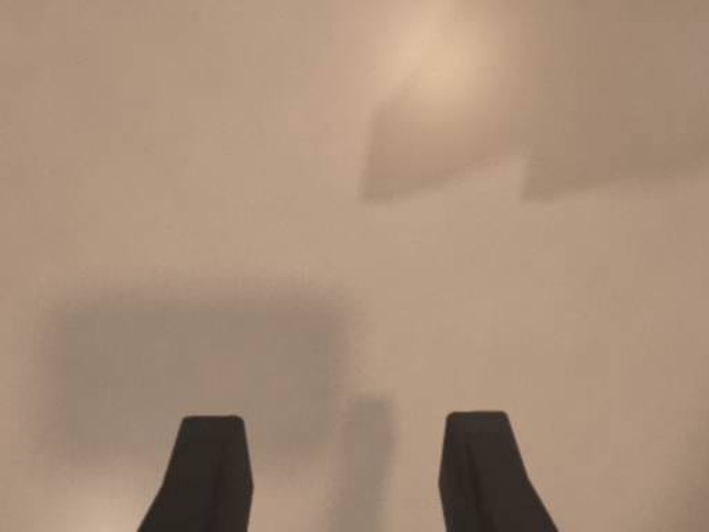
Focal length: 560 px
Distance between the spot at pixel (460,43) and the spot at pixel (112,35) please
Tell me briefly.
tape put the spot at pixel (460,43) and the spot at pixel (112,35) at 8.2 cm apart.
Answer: It comes to 8.2 cm.
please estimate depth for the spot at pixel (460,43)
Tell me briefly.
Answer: It's 13.3 cm away.
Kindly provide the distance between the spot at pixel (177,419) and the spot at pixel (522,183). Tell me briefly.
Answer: I get 10.5 cm.
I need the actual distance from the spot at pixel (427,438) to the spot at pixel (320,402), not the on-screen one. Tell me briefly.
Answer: It comes to 2.9 cm.
